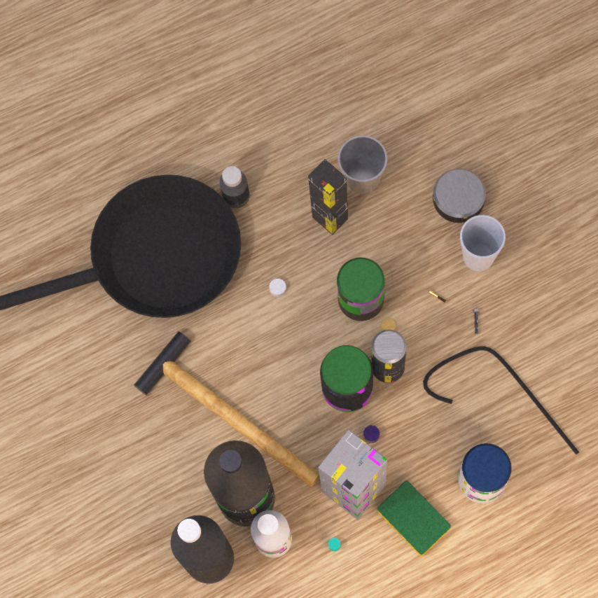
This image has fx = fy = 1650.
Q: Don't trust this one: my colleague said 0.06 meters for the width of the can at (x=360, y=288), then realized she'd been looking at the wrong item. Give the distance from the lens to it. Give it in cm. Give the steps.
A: True span ≈ 7.1 cm
Endpoints: (337, 289), (384, 289)
Apparent span = 384 − 337 = 47 px
Distance = focal length × true span ÷ apparent span = 1650 × 7.1 ÷ 47 = 249.3 cm
